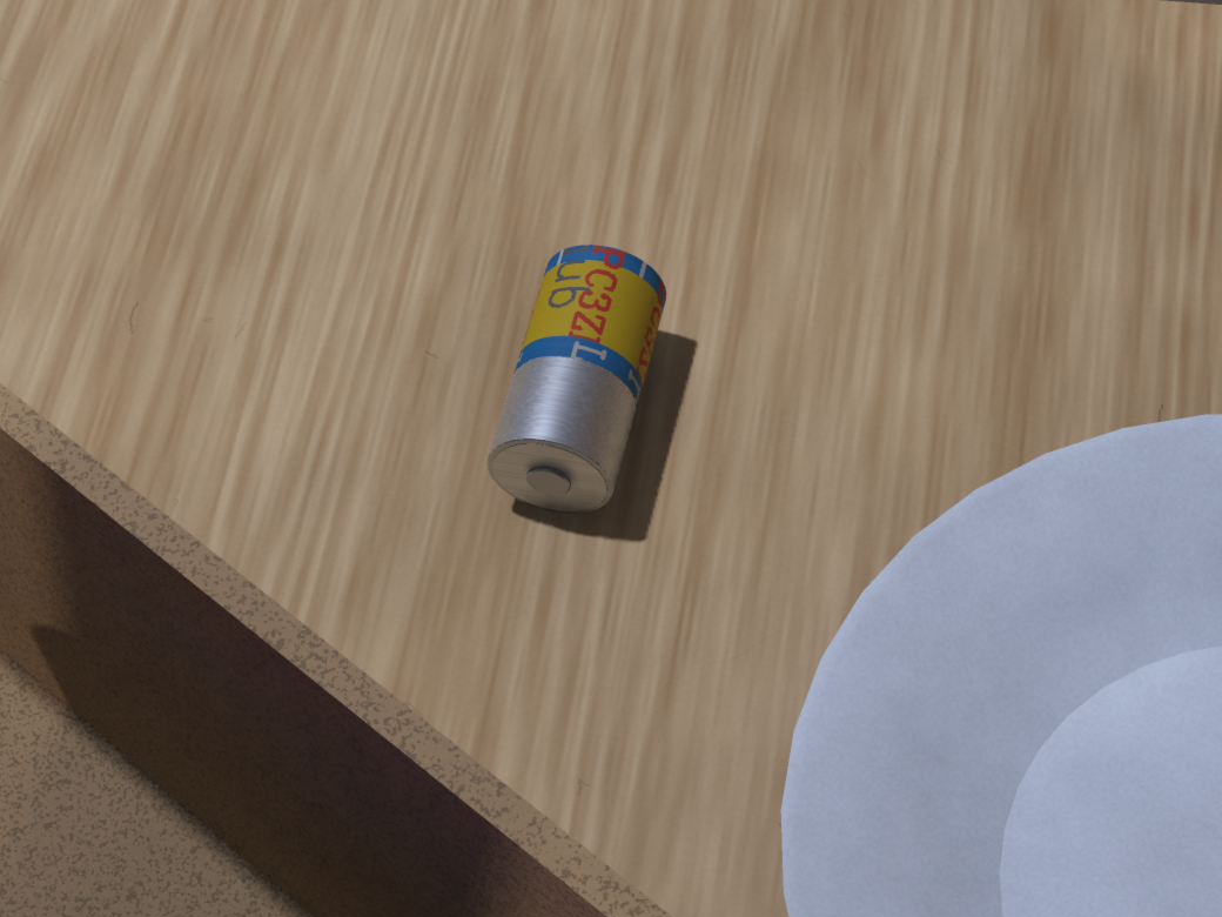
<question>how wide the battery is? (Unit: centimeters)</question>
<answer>roughly 2.5 centimetres</answer>
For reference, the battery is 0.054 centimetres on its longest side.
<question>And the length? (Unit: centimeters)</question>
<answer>That 0.054 centimetres doesn't fit this picture. I'd estimate 5.6 centimetres.</answer>
